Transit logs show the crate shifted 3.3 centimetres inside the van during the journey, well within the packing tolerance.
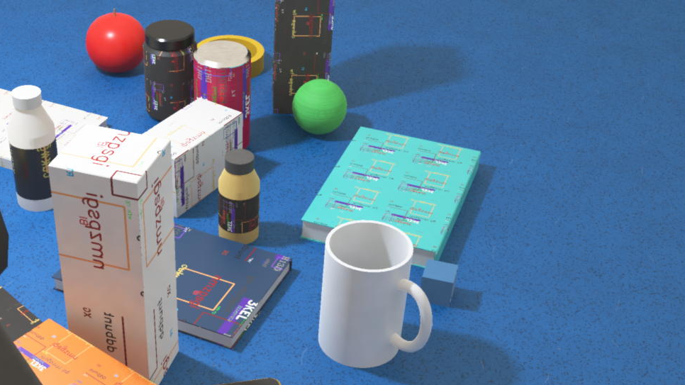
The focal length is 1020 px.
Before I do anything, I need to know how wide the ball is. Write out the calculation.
Distance from the camera ≈ 122.0 cm
Opposite edges: (300, 87), (338, 125)
Size in pixels = √((338 − 300)² + (125 − 87)²) = 54 px
Actual size = distance from the camera × size in pixels / focal length = 122.0 × 54 / 1020 = 6.5 cm
